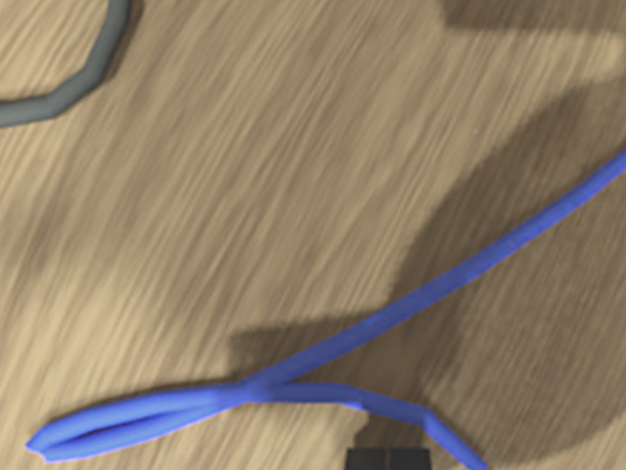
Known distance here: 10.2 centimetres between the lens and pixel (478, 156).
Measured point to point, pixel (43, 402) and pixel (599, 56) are 12.8 centimetres apart.
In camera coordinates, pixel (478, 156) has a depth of 10.2 centimetres.
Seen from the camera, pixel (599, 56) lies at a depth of 10.6 centimetres.
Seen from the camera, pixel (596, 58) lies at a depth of 10.6 centimetres.
